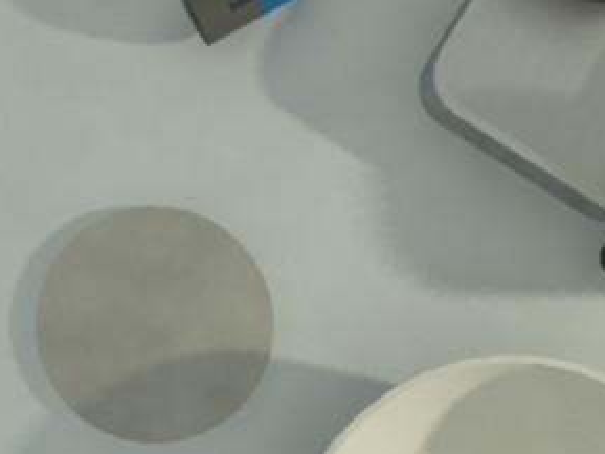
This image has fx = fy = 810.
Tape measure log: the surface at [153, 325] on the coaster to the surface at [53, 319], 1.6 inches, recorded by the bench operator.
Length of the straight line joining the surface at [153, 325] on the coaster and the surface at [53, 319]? 1.6 inches
